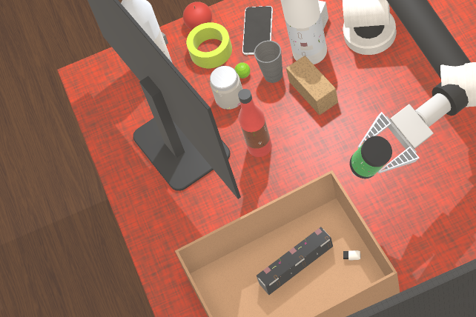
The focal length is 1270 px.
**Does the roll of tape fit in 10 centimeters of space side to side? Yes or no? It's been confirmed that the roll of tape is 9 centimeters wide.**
Yes.

